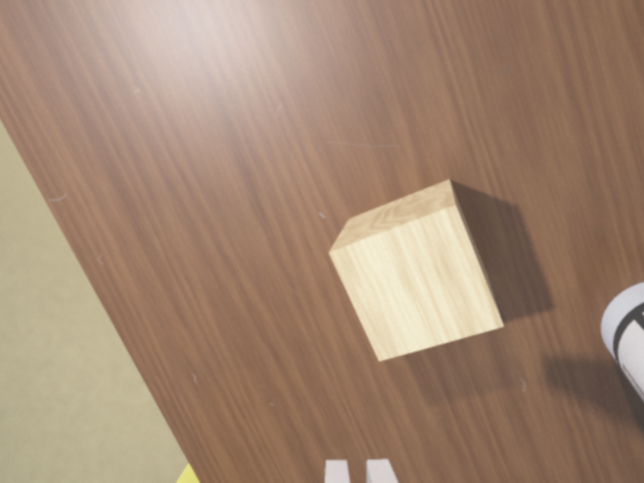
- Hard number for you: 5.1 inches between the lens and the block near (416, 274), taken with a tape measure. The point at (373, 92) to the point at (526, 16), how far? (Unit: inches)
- 1.9 inches
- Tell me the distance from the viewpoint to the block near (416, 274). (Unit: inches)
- 5.1 inches
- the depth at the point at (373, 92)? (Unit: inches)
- 6 inches
